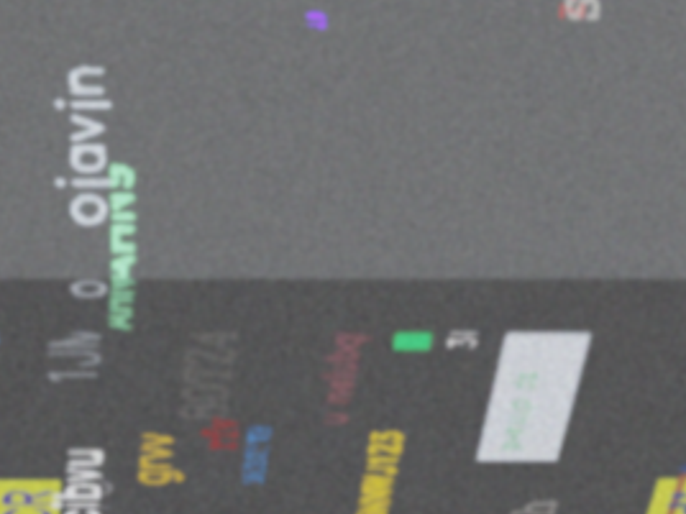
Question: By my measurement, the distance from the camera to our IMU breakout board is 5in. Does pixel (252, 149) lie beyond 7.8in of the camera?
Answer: Yes.

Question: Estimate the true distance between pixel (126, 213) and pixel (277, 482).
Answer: About 1.4in.

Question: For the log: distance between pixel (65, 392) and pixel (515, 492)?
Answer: Estimated: 1.6in.

